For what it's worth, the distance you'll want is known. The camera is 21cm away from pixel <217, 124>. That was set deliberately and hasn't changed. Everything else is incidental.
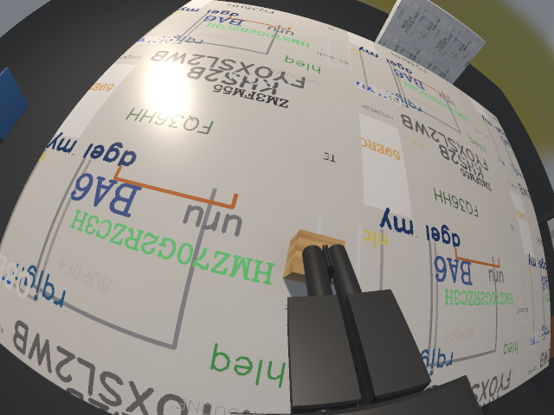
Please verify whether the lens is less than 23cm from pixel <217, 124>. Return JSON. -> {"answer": true}
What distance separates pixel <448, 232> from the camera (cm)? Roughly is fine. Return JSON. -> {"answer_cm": 22}
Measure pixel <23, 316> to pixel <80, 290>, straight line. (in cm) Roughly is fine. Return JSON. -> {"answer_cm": 7}
